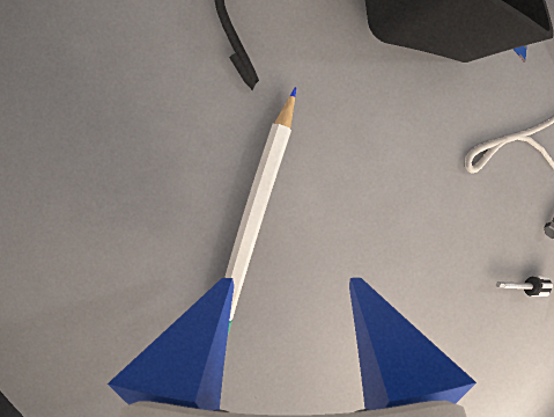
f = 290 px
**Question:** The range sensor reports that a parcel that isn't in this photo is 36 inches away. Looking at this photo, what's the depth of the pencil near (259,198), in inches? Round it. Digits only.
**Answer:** 6

